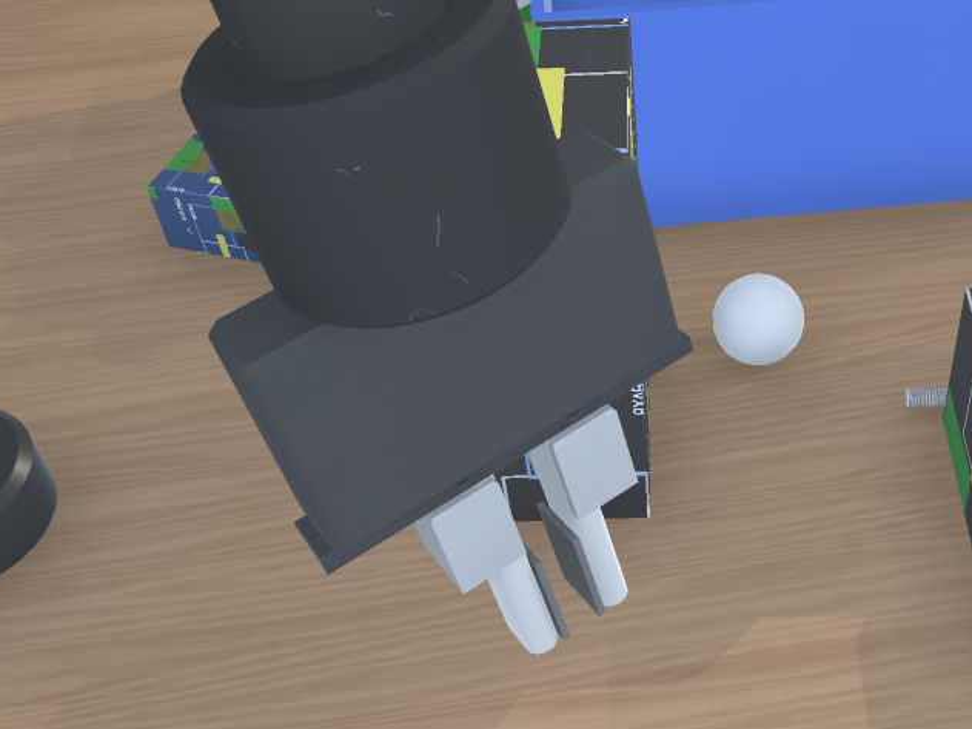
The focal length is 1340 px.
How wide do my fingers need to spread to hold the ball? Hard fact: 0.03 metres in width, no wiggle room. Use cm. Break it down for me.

Physical size = 3.0 cm (given)
There's nothing to calculate: the width is 3.0 cm.
